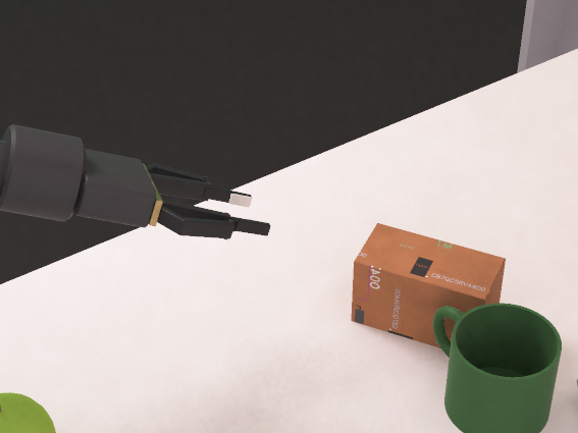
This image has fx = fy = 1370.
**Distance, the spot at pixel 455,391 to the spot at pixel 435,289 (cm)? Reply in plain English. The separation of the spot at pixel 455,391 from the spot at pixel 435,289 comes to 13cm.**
It comes to 13 centimetres.

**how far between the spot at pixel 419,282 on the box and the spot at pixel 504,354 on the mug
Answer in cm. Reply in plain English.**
I get 13 centimetres.

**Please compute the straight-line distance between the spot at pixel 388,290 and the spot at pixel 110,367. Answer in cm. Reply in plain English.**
Straight line: 34.7 centimetres.

